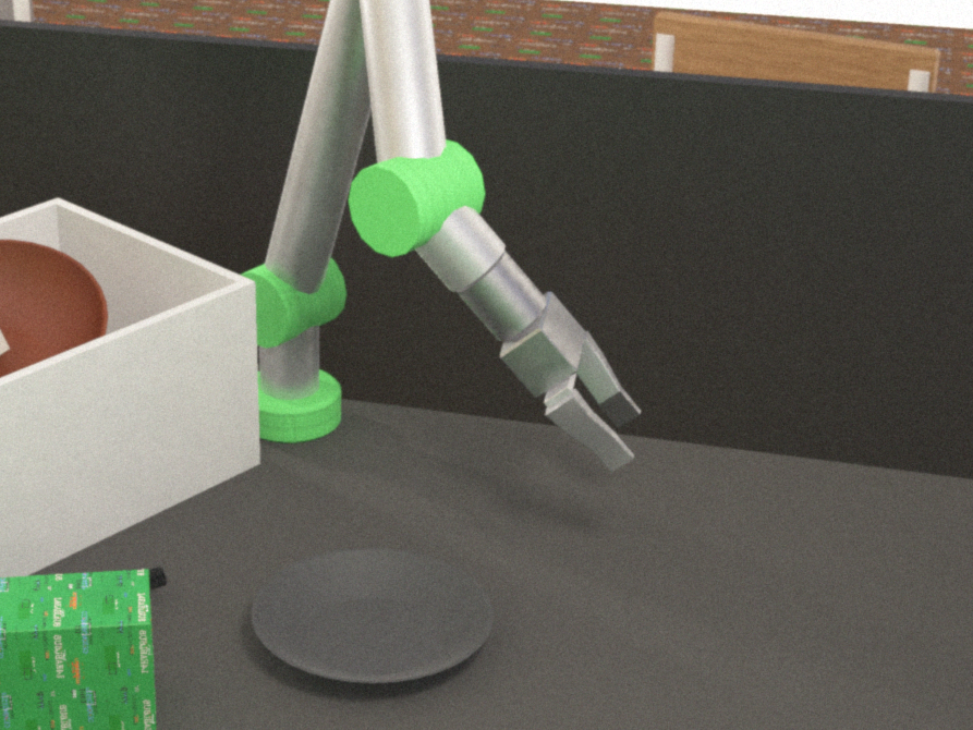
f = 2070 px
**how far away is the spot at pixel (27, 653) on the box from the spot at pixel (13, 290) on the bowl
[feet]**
1.4 ft.

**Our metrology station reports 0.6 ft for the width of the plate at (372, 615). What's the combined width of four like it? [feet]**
2.4 ft.

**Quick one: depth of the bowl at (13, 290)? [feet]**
5.9 ft.

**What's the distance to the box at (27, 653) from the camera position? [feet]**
4.7 ft.

